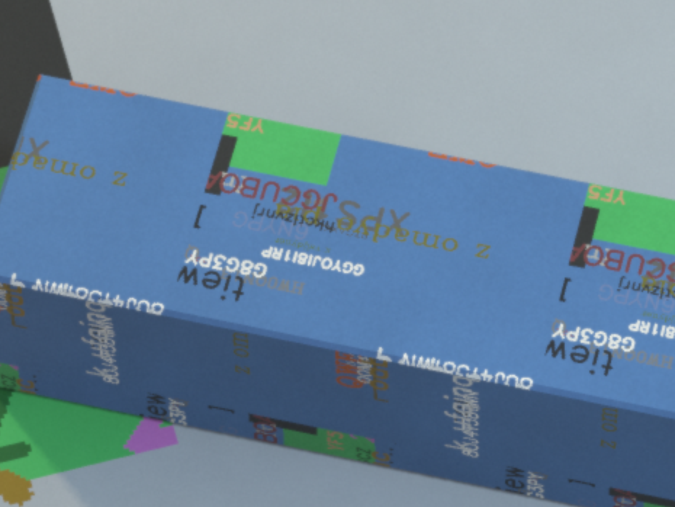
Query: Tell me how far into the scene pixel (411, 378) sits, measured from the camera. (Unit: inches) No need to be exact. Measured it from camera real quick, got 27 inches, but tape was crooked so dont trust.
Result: 34
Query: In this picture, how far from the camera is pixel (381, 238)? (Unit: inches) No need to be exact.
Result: 34
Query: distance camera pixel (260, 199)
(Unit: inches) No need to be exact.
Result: 34
